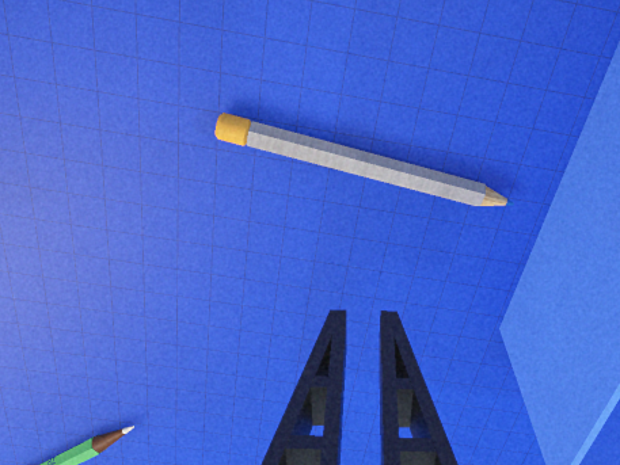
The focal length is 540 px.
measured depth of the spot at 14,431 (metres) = 0.266
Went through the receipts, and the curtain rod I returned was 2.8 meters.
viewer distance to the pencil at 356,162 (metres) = 0.177
